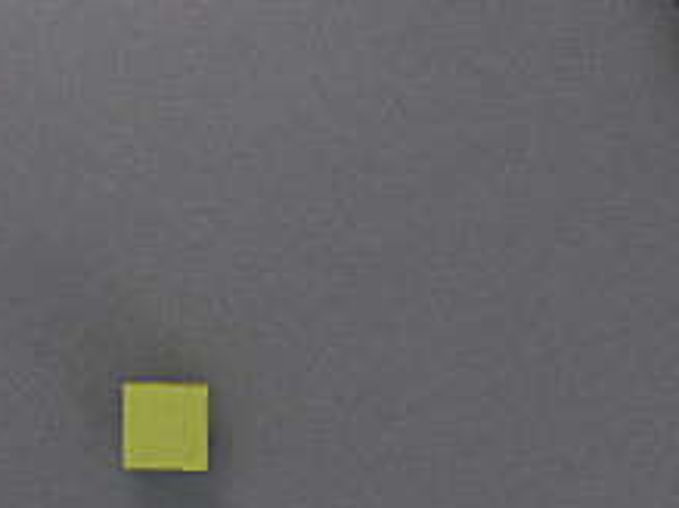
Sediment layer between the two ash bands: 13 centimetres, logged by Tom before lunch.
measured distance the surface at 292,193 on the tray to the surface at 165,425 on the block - 7.2 centimetres
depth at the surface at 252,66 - 39.1 centimetres
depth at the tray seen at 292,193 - 39 centimetres
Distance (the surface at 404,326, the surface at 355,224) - 3 centimetres
